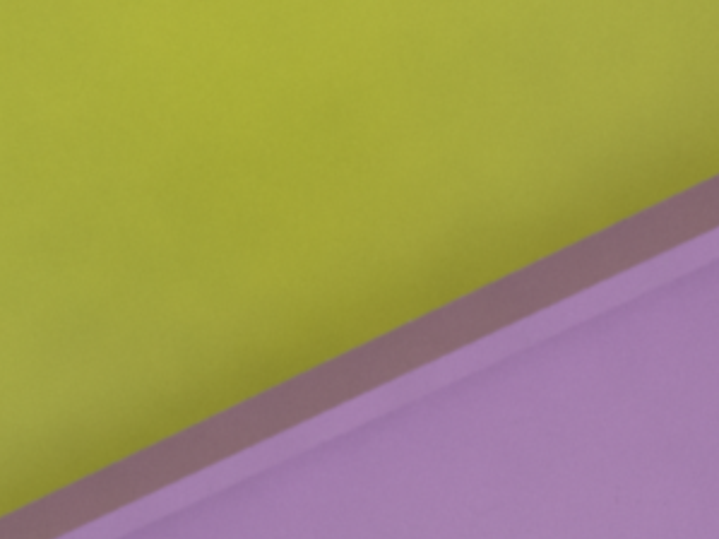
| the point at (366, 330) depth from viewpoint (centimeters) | 18.2 |
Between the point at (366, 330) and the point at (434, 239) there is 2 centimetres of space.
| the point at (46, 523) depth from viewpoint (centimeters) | 17.8 |
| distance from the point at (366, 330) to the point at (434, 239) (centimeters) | 2 |
